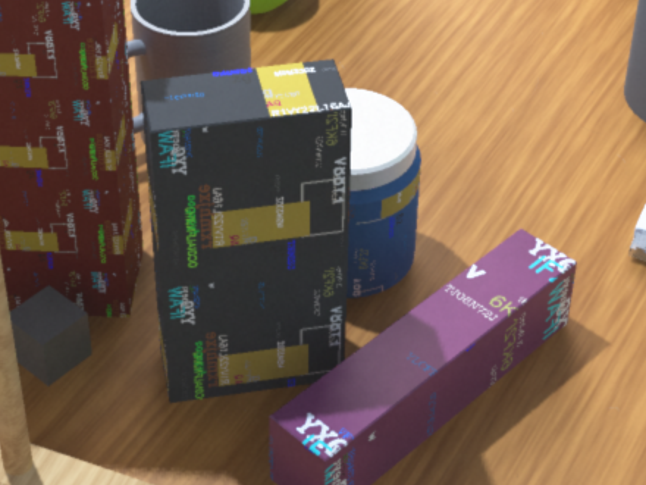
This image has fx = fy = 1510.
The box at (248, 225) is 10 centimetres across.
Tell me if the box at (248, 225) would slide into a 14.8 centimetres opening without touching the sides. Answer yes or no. Yes.
